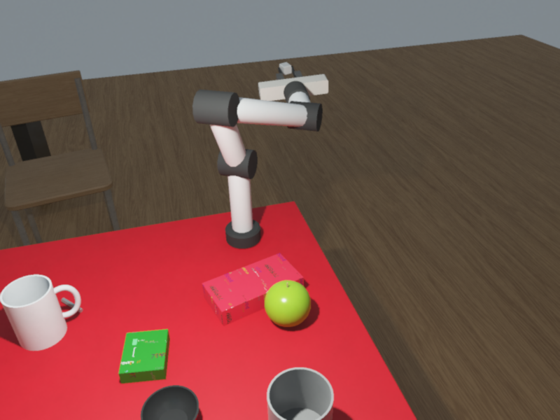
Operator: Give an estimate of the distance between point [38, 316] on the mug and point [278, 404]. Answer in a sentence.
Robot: From point [38, 316] on the mug to point [278, 404] it is 429 mm.
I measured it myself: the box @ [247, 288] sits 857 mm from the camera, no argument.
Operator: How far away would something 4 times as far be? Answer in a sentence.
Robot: Going by the figure you gave, it's 3428 mm.
